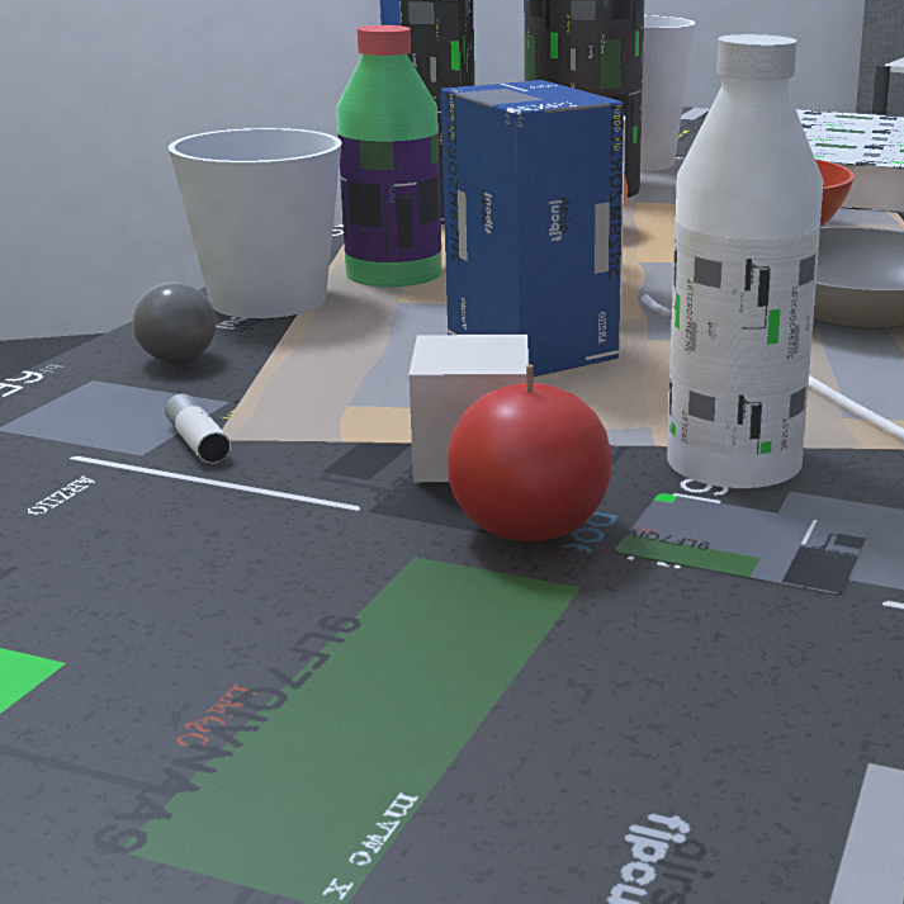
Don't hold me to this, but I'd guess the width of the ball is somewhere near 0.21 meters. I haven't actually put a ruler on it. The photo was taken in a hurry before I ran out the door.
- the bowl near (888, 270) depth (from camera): 0.82 meters
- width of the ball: 0.04 meters
